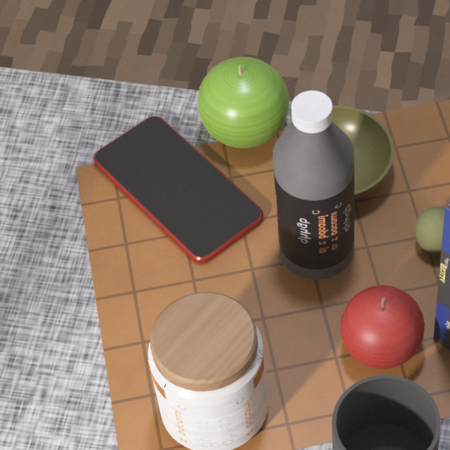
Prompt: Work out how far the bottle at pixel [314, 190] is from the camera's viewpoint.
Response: 108 centimetres

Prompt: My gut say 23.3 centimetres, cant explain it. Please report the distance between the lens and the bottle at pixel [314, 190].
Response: 108 centimetres

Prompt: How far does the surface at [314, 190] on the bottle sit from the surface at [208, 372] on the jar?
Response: 16.6 centimetres

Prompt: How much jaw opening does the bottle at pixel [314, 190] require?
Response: 6.1 centimetres

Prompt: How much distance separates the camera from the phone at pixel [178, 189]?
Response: 122.2 centimetres

